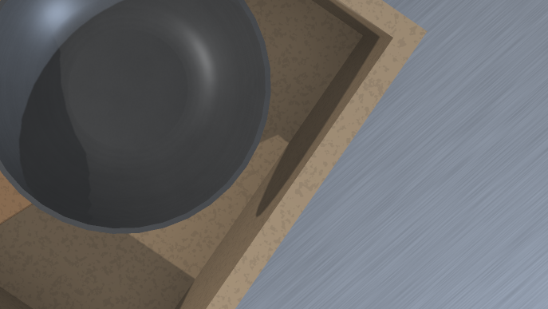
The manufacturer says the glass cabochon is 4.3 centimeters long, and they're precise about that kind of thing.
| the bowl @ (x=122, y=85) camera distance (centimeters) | 79.7 |
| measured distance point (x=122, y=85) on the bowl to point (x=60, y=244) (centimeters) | 16.6 |
